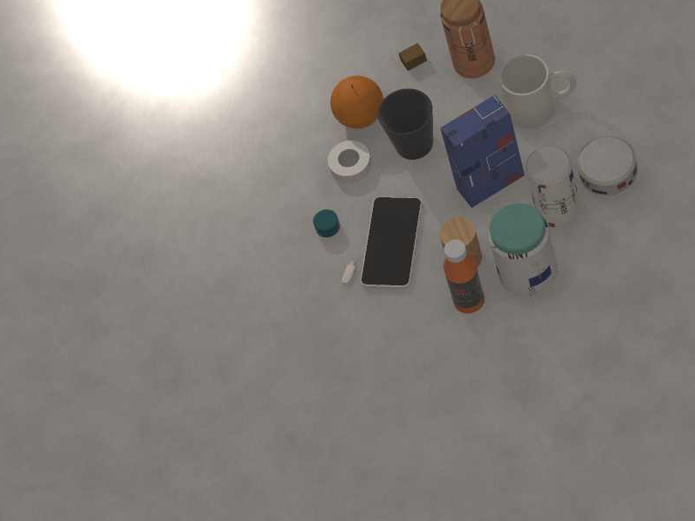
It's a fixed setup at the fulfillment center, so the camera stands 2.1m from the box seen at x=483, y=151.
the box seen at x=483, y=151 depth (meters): 2.1
